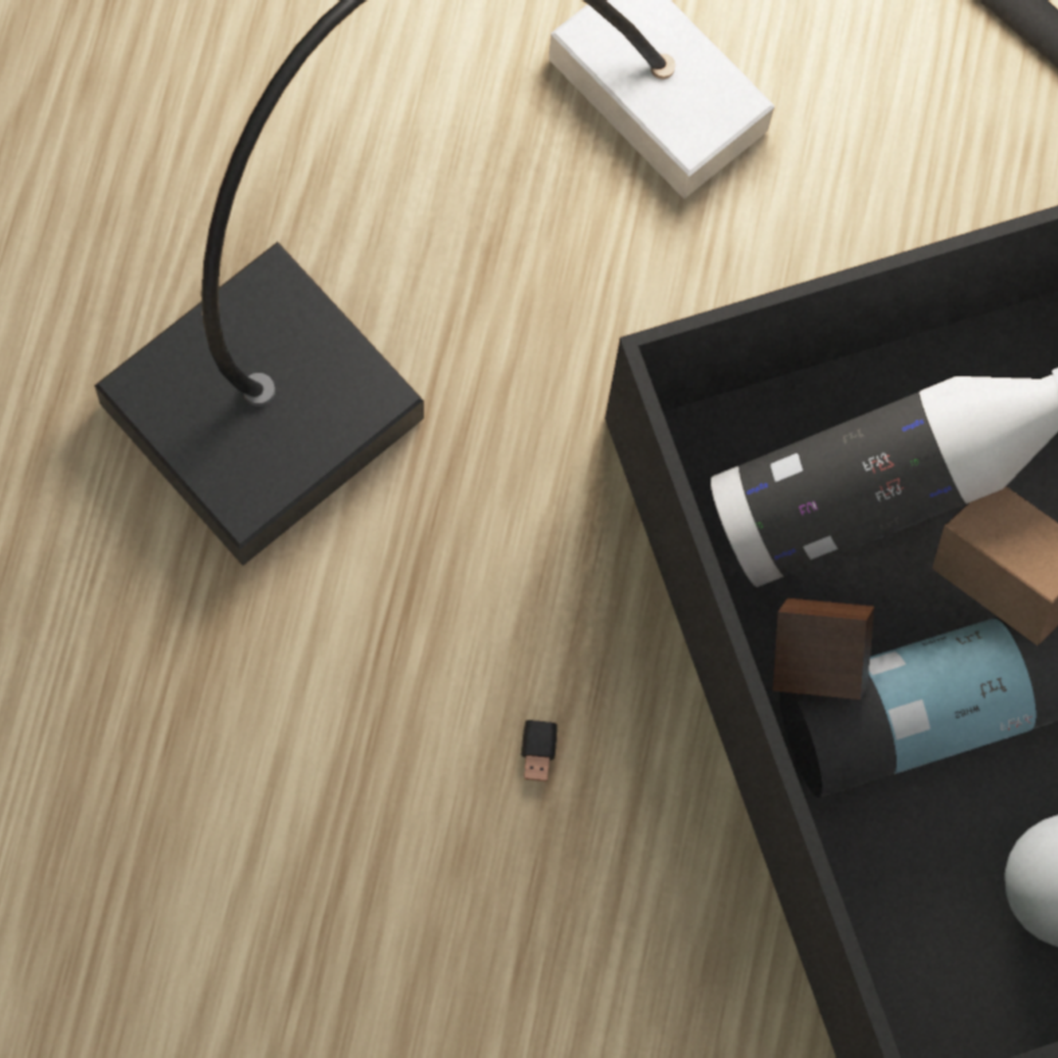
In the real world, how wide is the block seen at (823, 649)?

0.05 m

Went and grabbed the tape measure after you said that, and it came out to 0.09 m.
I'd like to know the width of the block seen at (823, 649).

0.09 m

